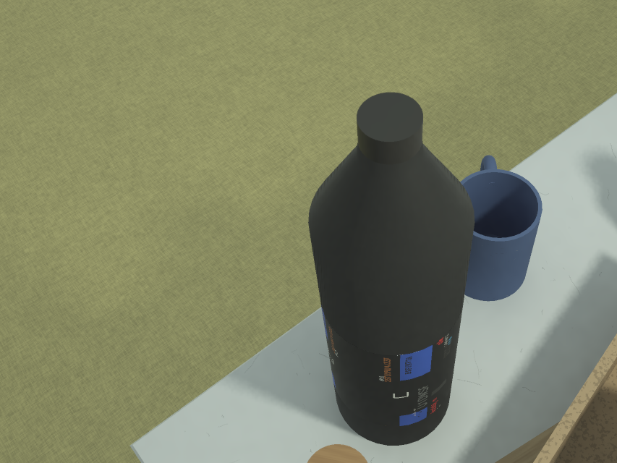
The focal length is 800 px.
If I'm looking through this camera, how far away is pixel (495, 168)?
630 mm

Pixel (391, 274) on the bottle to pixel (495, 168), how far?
266 mm

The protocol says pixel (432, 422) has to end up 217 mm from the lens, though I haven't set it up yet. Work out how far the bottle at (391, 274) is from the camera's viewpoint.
396 mm

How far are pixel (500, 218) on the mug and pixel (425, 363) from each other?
218 mm

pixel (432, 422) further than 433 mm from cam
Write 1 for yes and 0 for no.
1

